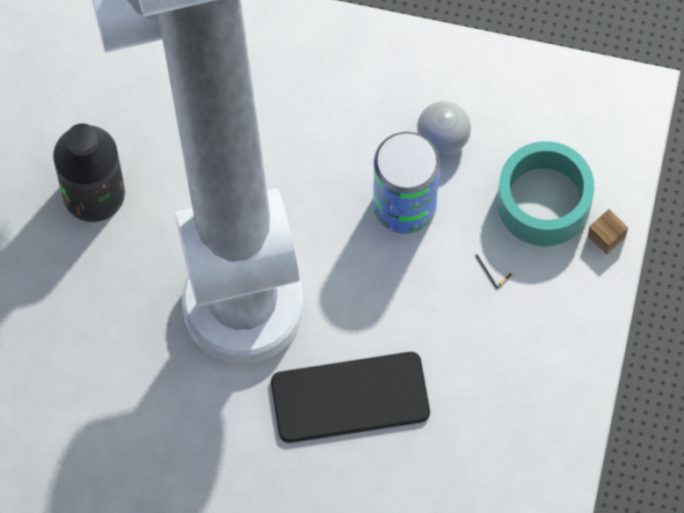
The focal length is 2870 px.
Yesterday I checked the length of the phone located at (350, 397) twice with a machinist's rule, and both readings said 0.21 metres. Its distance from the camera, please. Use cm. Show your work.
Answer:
Physical size ~ 21.0 cm (from the question)
Edge pixels: (275, 408), (425, 385)
Size in the image = sqrt((425 - 275)**2 + (408 - 385)**2) = 152 px
Distance from the camera = focal length * physical size / size in the image = 2870 * 21.0 / 152 = 396.5 cm
